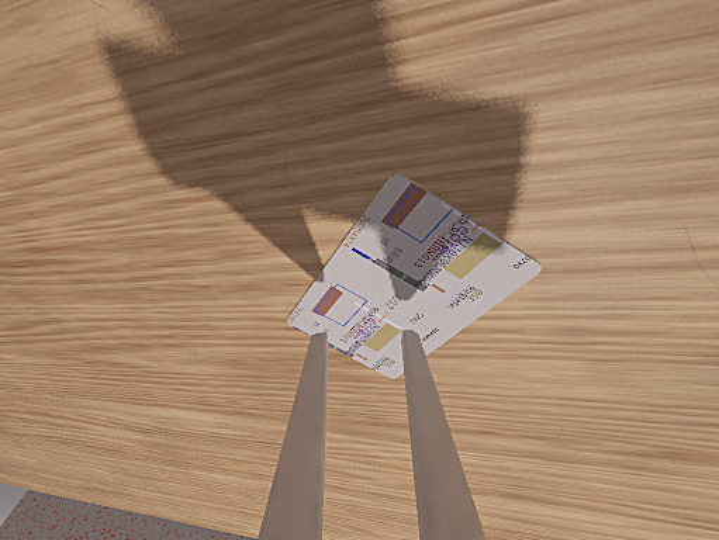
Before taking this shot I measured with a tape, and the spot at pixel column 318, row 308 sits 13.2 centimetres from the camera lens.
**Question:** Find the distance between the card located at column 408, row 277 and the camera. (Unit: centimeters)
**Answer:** 11.4

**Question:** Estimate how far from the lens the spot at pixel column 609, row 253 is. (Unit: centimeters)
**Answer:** 9.5

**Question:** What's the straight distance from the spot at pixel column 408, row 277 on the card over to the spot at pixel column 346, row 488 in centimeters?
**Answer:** 17.8

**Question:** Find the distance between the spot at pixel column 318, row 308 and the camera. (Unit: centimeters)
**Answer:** 13.2

